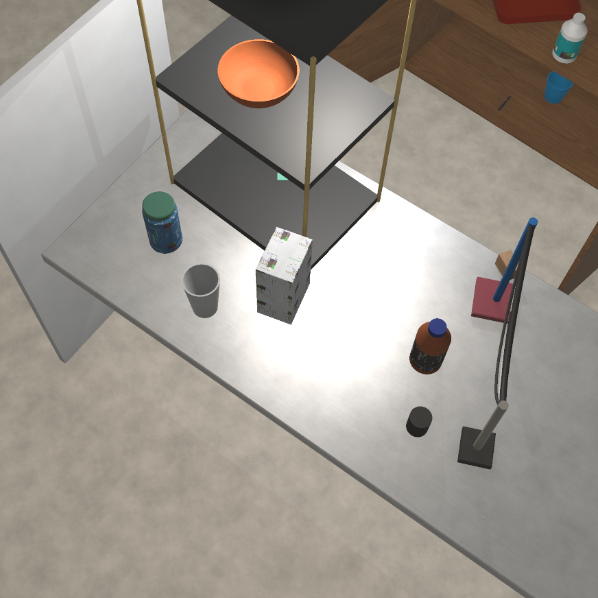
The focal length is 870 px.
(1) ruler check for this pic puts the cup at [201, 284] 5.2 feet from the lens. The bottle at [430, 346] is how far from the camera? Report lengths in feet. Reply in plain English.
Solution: The range from the camera to the bottle at [430, 346] is 4.8 feet.
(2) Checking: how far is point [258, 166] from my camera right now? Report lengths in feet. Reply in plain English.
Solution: The z-distance from the camera to point [258, 166] is 5.7 feet.
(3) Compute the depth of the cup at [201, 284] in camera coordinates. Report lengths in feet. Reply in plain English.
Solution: The camera is separated from the cup at [201, 284] by 5.2 feet.
